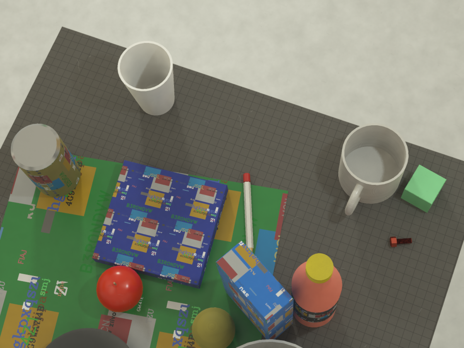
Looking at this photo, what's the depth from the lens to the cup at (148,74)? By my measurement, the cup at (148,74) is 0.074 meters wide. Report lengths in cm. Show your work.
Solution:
Real size ≈ 7.4 cm (your figure)
Edge pixels: (130, 92), (172, 61)
Size in pixels = √((172 - 130)² + (92 - 61)²) = 52 px
Focal length ≈ 850 px
Depth = focal length × real size / size in pixels = 850 × 7.4 / 52 = 121.0 cm
